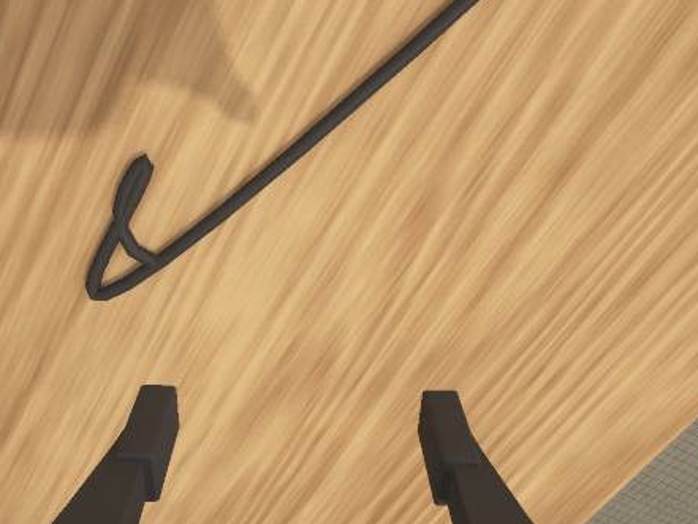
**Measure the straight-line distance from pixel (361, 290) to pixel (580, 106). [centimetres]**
~9.3 cm

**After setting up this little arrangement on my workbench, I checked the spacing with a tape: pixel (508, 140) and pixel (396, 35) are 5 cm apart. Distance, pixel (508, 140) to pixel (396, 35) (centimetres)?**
5 cm

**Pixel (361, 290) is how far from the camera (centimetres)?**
~21.6 cm

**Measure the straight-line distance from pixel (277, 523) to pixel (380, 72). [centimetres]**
~19.8 cm

